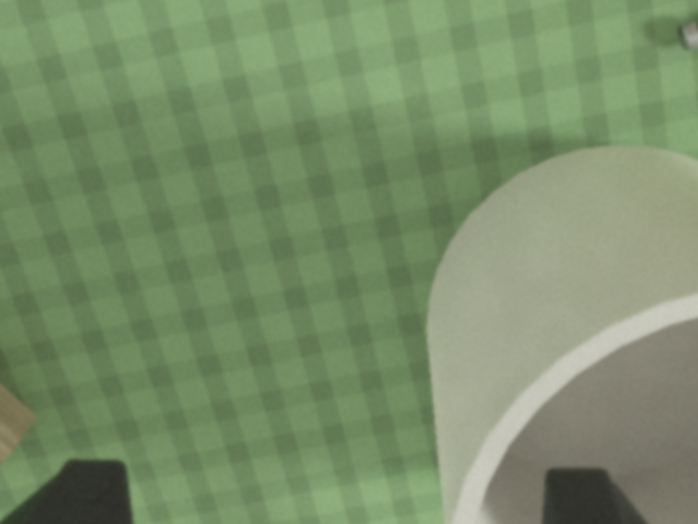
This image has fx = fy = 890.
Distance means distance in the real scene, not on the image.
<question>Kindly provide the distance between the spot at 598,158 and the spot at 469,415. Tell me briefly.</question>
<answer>They're about 7.2 cm apart.</answer>
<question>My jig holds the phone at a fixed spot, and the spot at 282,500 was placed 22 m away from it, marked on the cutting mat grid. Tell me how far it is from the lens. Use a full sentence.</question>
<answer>Roughly 21.5 cm. The 22 m figure must have the wrong number or unit.</answer>
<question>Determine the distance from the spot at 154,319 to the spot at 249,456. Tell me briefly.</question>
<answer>That's roughly 4 cm.</answer>
